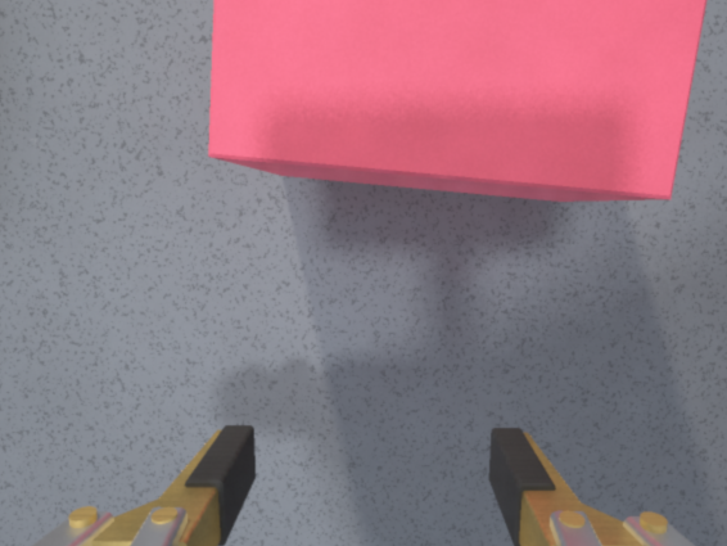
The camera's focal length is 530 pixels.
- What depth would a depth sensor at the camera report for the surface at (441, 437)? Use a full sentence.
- Along the camera's viewing axis, the surface at (441, 437) is 225 mm out.
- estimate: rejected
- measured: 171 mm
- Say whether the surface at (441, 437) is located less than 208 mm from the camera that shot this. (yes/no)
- Yes.
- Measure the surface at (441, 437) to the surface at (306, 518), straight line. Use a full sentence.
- Taking depth into account, the surface at (441, 437) and the surface at (306, 518) are 54 mm apart.
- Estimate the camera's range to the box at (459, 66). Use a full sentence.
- The range from the camera to the box at (459, 66) is 94 mm.
